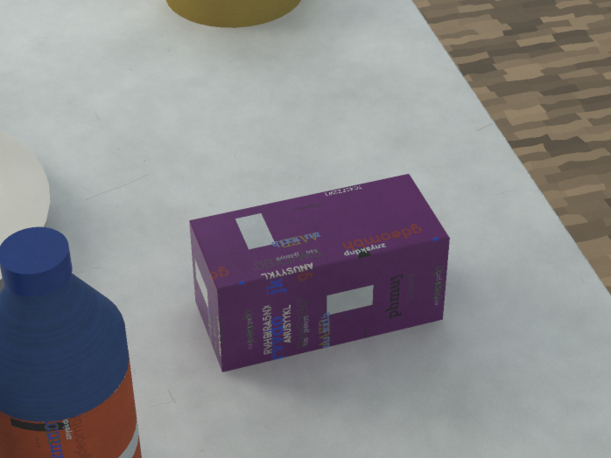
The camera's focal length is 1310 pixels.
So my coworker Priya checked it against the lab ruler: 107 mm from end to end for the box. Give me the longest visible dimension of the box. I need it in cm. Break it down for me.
True size = 10.7 cm, as given
There's nothing to calculate: the length is 10.7 cm.
